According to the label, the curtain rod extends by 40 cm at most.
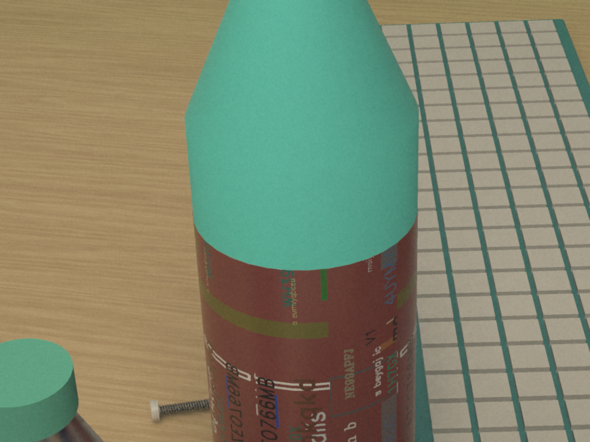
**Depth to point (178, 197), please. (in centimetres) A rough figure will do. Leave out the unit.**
77

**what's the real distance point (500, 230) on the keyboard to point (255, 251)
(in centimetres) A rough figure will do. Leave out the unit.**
28

